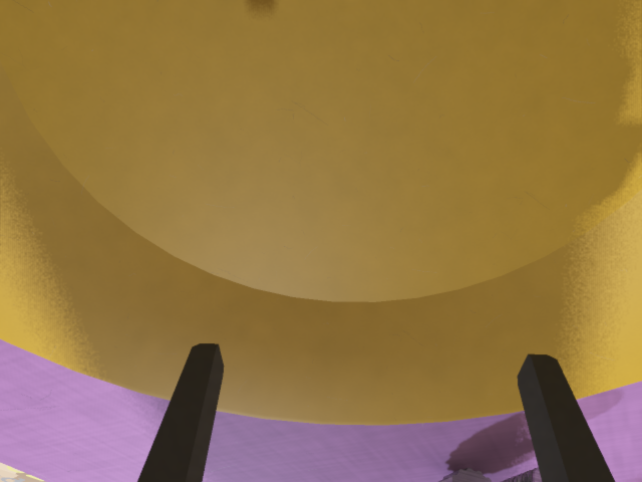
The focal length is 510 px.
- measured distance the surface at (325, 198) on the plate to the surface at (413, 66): 1.5in.
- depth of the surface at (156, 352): 6.2in.
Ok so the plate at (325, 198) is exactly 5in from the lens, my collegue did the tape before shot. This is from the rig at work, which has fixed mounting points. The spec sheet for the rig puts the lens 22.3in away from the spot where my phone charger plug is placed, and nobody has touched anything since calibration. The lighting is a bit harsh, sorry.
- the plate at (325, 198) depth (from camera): 5in.
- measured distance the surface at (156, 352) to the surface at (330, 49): 4.4in.
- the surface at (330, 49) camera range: 3.9in.
